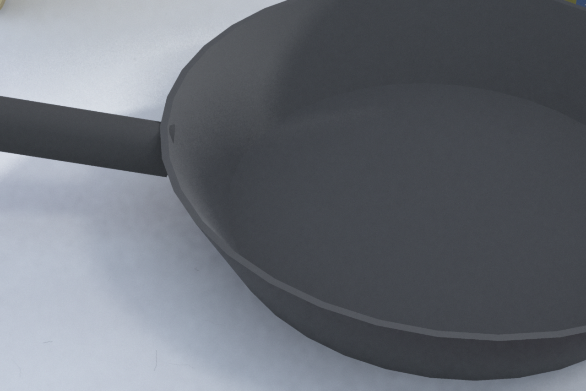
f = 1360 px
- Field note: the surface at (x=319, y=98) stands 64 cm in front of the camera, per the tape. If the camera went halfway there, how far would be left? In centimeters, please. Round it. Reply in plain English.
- That would be 32 cm.
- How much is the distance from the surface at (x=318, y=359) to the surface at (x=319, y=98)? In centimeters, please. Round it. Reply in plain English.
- The straight-line distance between the surface at (x=318, y=359) and the surface at (x=319, y=98) is 16 cm.
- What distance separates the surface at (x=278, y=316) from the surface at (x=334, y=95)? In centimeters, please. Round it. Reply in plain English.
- The distance from the surface at (x=278, y=316) to the surface at (x=334, y=95) is 15 cm.
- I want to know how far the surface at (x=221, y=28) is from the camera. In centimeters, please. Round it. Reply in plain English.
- The surface at (x=221, y=28) has a depth from the camera of 69 cm.
